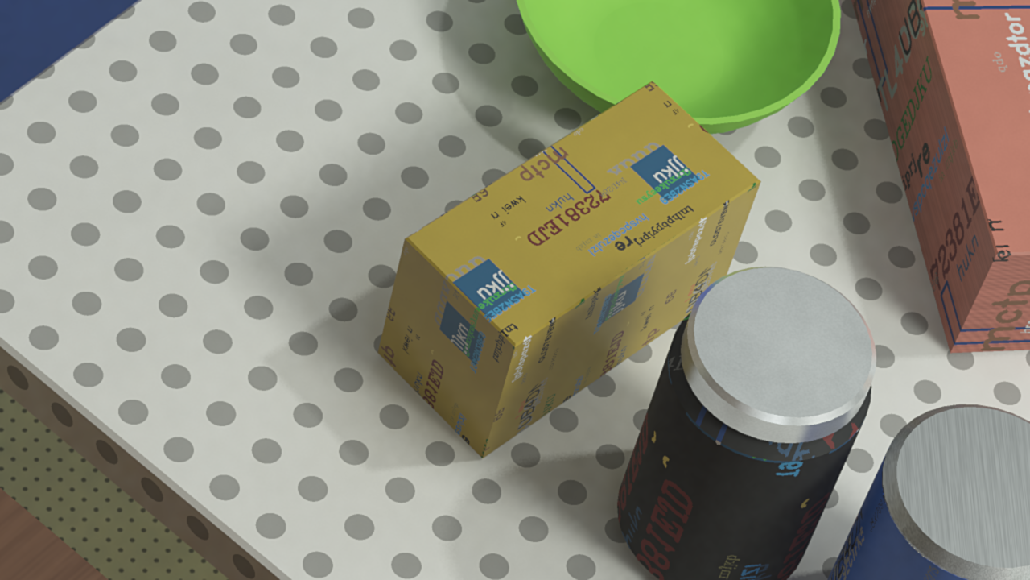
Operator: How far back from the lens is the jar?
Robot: roughly 46.4 in
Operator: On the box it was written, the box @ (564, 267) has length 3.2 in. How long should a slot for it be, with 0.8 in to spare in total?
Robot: 4 in
